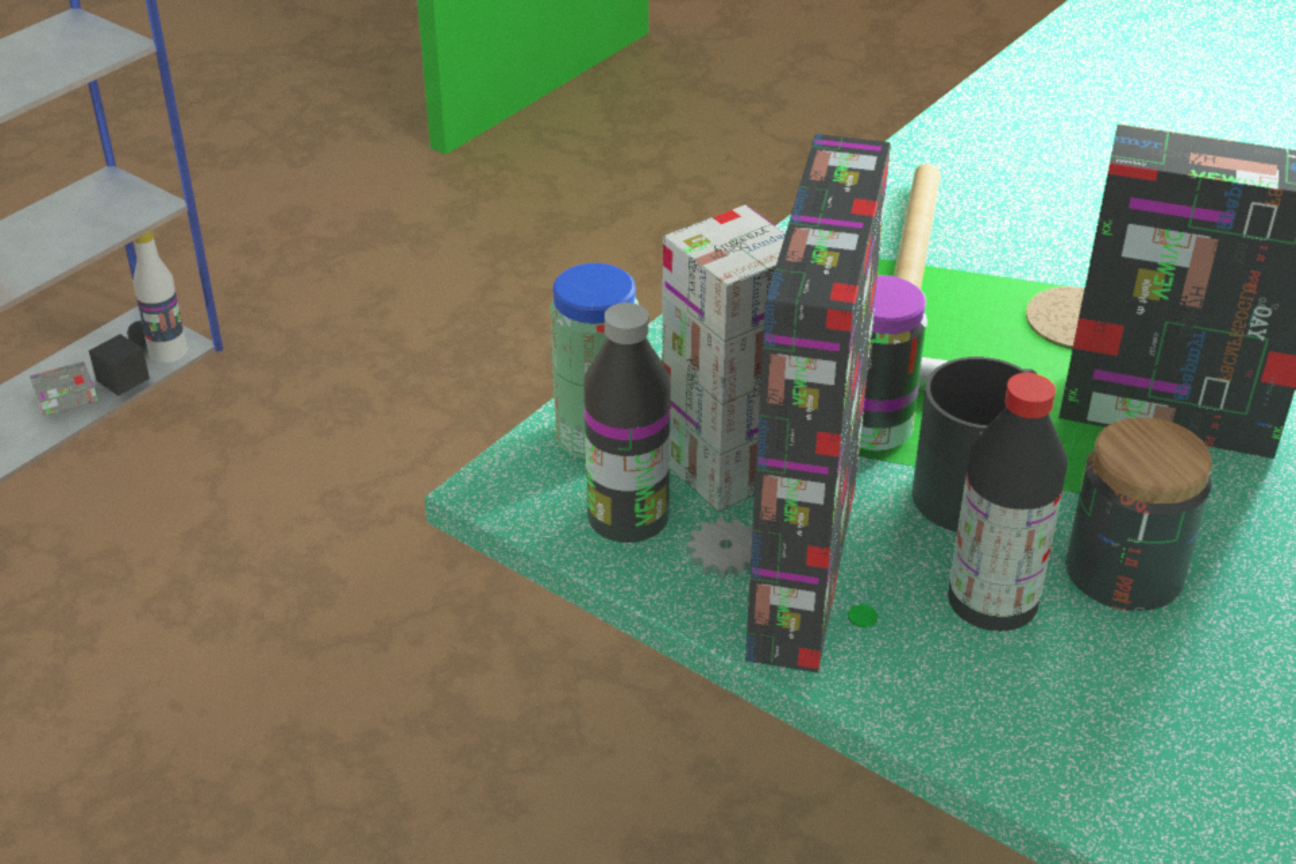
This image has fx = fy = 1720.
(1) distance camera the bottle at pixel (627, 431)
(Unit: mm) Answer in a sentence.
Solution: The distance between the lens and the bottle at pixel (627, 431) is 1186 millimeters.
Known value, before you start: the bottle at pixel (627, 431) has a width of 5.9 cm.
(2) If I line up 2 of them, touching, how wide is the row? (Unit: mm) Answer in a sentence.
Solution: It works out to 118 millimeters.
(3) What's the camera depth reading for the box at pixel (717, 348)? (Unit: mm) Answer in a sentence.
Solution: The distance from the camera to the box at pixel (717, 348) is 1187 millimeters.
